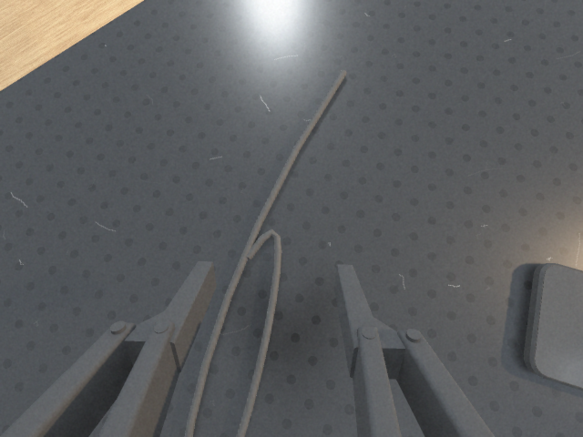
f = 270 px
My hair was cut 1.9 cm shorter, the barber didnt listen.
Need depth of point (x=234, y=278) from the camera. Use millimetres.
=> Close to 199 mm.
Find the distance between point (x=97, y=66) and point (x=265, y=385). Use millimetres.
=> Somewhere around 303 mm.
